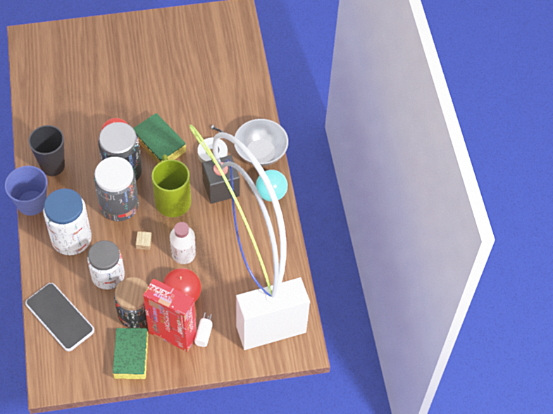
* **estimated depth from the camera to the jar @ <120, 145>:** 2.4 metres.
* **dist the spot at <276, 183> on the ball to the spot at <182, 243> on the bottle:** 0.25 metres.
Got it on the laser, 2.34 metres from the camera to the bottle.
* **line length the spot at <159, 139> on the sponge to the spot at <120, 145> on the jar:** 0.15 metres.
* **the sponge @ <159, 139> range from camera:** 2.53 metres.
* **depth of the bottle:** 2.34 metres.
